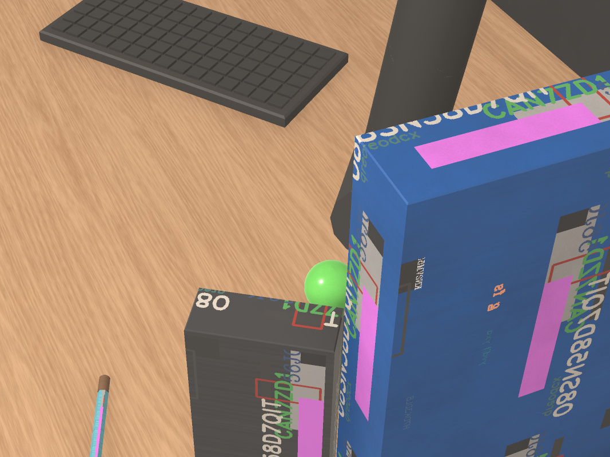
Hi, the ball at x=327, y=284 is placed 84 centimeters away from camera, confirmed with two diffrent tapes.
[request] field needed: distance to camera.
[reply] 84 centimeters
